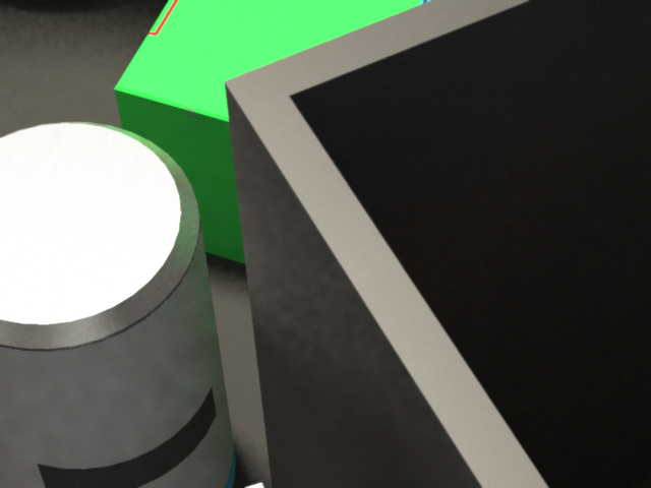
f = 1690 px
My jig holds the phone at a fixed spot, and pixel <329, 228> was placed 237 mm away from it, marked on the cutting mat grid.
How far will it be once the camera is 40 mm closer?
197 mm
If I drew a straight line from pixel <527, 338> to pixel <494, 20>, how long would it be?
~99 mm
